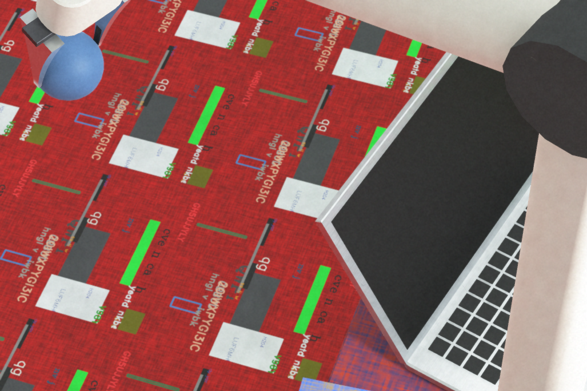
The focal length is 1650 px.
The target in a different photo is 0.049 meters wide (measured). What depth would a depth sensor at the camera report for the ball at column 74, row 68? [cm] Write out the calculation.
True span: about 4.1 cm
Opposite edges: (52, 59), (102, 75)
Span in the image = sqrt((102 - 52)^2 + (75 - 59)^2) = 52 px
Depth = focal length * true span / span in the image = 1650 * 4.1 / 52 = 130.1 cm
